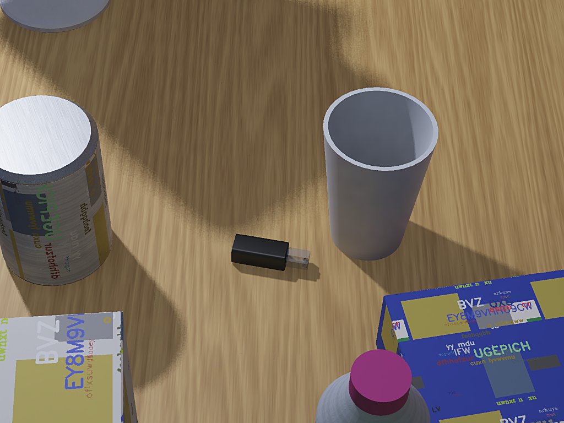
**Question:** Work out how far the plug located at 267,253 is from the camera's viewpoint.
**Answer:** The depth is 0.758 m.

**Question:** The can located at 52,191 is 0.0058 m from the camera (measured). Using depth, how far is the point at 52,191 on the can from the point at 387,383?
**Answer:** About 0.245 m, straight-line.

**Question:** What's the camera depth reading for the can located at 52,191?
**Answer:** Roughly 0.68 m. The 0.0058 m figure must have the wrong number or unit.

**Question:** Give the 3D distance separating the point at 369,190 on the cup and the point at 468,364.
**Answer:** Around 0.124 m.

